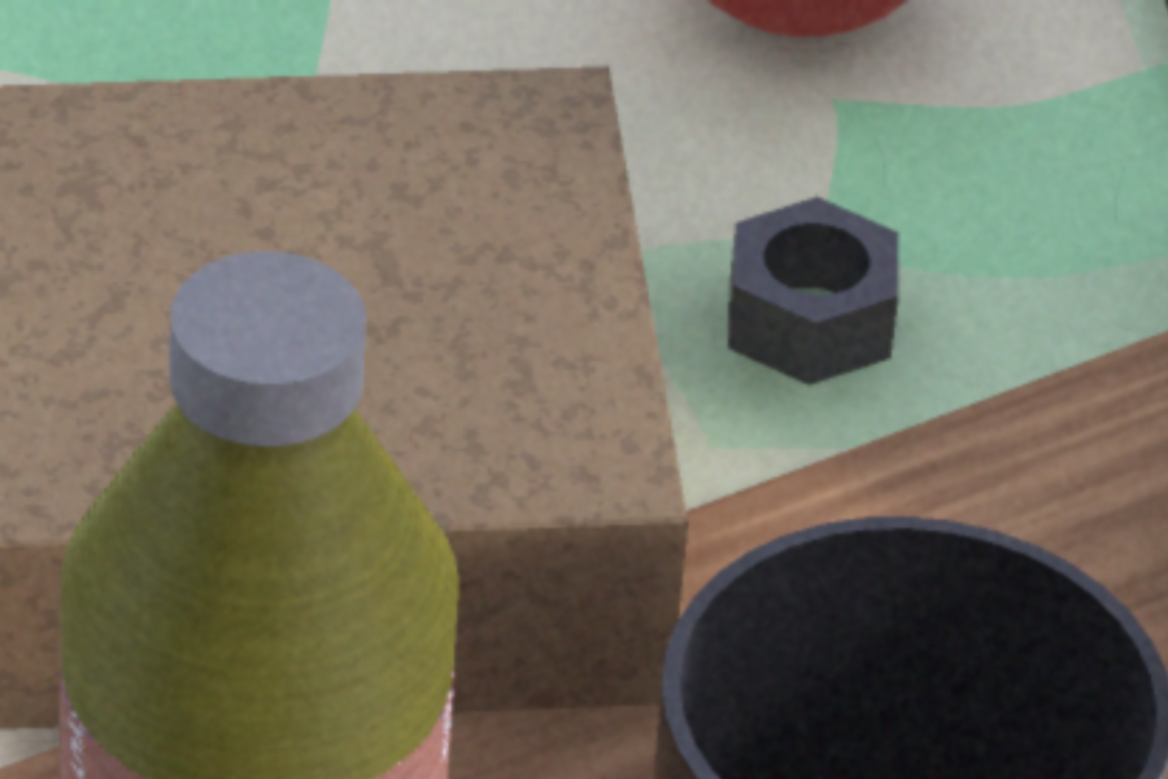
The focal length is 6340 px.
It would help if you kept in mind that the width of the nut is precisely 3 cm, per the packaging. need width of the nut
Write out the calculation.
Actual size ≈ 3.0 cm (your figure)
So the width is 3.0 cm.
